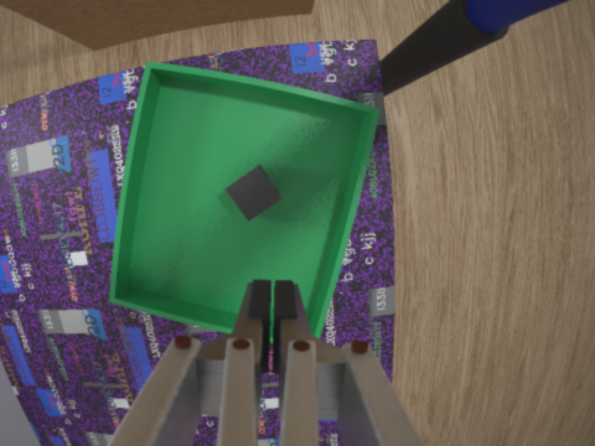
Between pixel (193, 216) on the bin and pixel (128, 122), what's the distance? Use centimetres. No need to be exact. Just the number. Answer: 16
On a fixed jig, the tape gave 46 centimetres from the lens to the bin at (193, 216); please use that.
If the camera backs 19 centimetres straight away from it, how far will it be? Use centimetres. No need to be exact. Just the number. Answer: 65
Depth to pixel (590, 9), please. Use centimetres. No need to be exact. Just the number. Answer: 105
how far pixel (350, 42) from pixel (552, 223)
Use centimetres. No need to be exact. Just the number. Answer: 126
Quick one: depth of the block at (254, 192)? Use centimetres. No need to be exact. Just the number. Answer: 41
